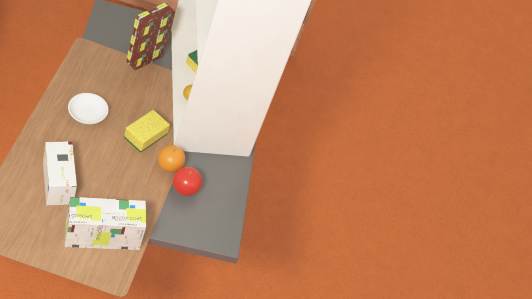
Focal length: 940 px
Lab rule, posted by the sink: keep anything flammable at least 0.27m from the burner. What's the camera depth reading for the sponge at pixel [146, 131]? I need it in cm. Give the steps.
True span ≈ 10.1 cm
Edges: (129, 142), (163, 119)
Apparent span = √((163 - 129)² + (142 - 119)²) = 41 px
Depth = focal length × true span / apparent span = 940 × 10.1 / 41 = 231.6 cm
